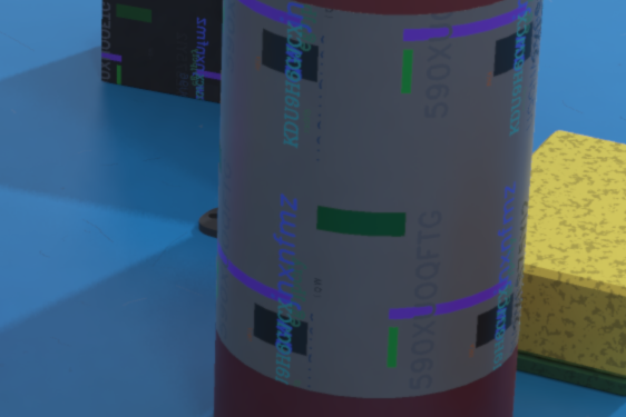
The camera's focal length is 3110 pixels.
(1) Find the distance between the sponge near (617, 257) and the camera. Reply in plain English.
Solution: Its depth is about 0.953 metres.
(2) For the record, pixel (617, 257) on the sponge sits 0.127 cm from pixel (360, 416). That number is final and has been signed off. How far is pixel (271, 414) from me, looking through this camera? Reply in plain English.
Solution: 0.876 metres.
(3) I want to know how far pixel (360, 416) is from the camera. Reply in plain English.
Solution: It's about 0.865 metres away.
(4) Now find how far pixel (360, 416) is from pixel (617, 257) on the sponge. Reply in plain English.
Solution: It looks closer to 0.127 metres, so I'd double-check that 0.127 cm.
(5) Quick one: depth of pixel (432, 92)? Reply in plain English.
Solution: Roughly 0.824 metres.
